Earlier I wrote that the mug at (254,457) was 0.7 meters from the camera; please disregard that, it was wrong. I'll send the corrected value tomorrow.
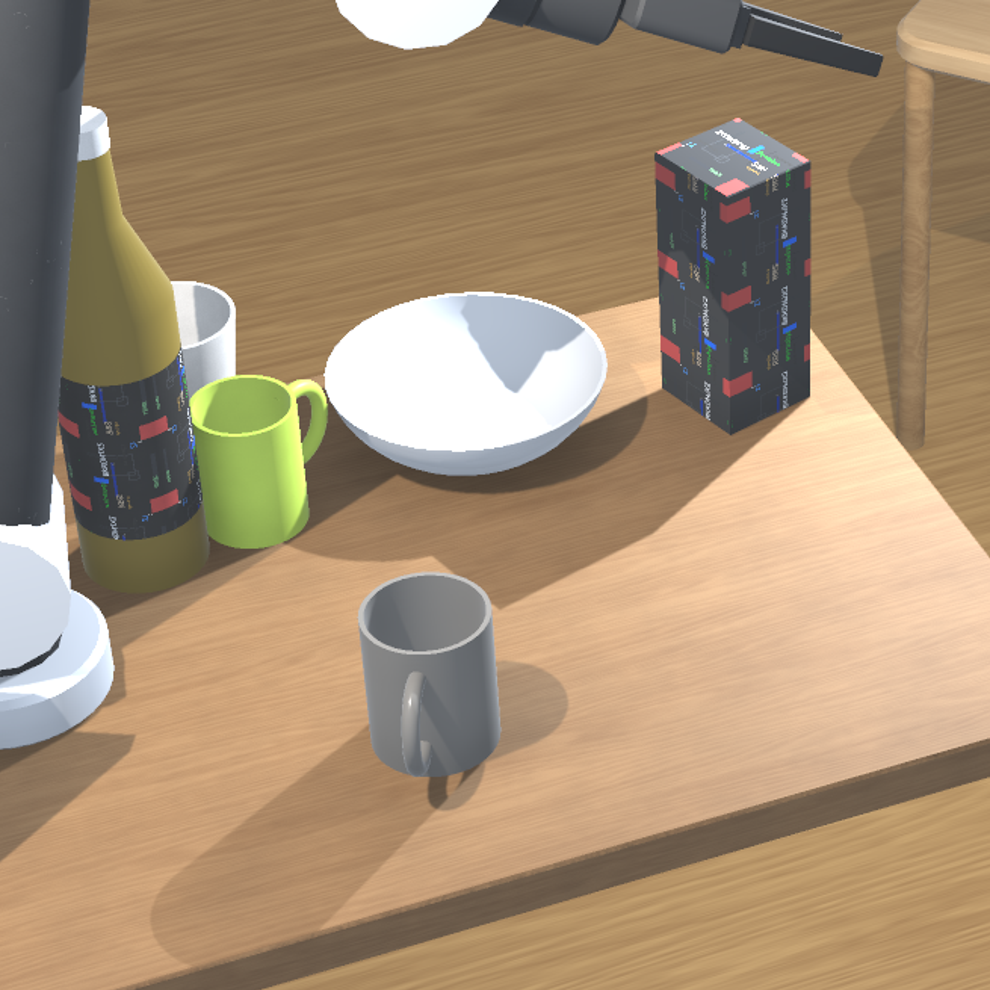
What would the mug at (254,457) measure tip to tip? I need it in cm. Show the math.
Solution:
Depth ≈ 197.4 cm
Edge pixels: (254, 374), (277, 544)
Apparent size = √((277 − 254)² + (544 − 374)²) = 172 px
Focal length ≈ 3240 px
True size = depth × apparent size / focal length = 197.4 × 172 / 3240 = 10.5 cm
